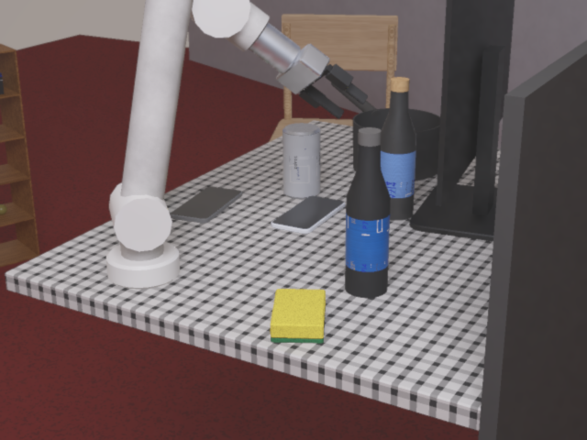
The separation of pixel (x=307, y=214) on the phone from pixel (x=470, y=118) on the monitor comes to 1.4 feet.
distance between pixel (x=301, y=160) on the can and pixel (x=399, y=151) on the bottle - 0.9 feet.
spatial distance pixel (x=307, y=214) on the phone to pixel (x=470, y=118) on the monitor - 1.4 feet.
